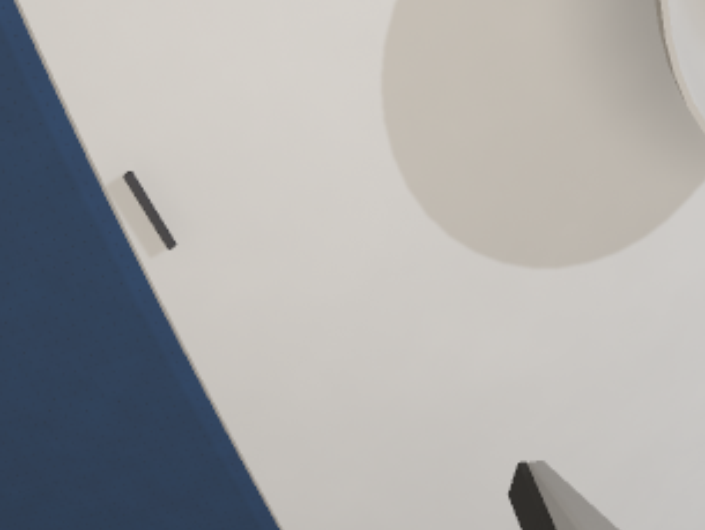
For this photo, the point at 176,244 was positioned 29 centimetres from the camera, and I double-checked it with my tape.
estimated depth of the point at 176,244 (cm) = 29
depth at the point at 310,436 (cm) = 35.9
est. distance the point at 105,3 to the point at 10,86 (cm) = 81.7
